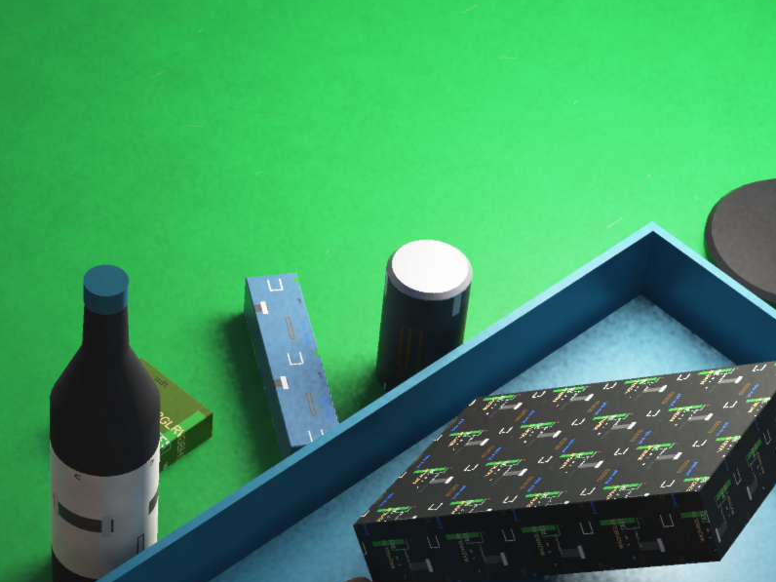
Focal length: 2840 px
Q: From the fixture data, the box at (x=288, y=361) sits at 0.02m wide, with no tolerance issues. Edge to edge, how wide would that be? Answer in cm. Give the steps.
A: Physical span = 2.0 cm, as given
No estimate is needed, so the answer is 2.0 cm.
